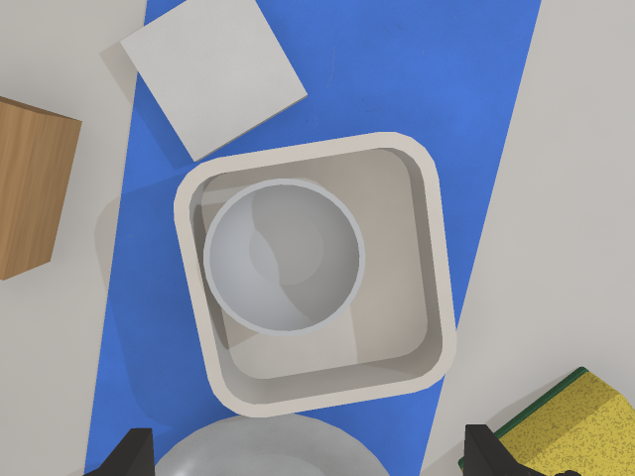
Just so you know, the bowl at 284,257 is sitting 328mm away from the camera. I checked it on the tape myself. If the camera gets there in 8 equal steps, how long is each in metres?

0.041 m.

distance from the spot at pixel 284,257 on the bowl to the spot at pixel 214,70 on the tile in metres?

Around 0.132 m.

